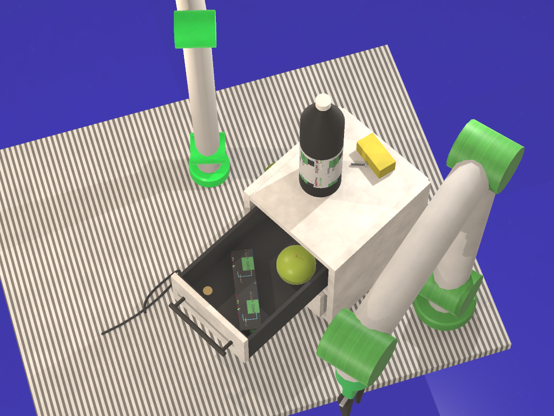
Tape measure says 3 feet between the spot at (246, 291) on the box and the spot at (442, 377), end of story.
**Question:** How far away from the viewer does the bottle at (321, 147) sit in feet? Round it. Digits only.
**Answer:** 10

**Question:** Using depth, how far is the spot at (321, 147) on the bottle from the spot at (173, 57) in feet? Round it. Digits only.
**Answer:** 5

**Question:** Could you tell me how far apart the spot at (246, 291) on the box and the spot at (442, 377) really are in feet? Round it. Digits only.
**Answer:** 3

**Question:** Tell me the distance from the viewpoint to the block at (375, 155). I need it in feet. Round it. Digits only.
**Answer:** 11

